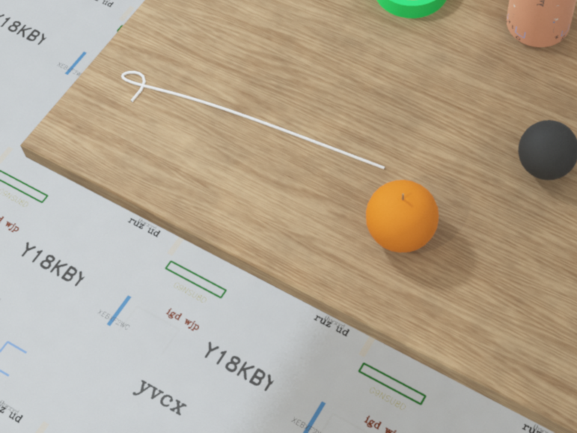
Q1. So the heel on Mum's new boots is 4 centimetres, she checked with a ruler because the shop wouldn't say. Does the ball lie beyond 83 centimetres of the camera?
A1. Yes

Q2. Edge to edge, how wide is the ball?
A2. 6 centimetres

